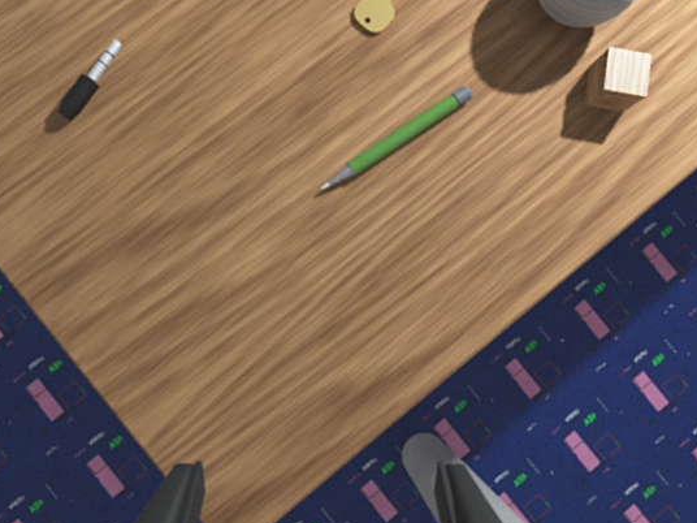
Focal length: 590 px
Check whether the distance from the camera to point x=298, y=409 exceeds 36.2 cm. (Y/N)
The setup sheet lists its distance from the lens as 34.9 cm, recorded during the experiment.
N

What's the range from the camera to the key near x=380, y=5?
approximately 37.3 cm

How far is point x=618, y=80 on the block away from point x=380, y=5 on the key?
approximately 15.1 cm

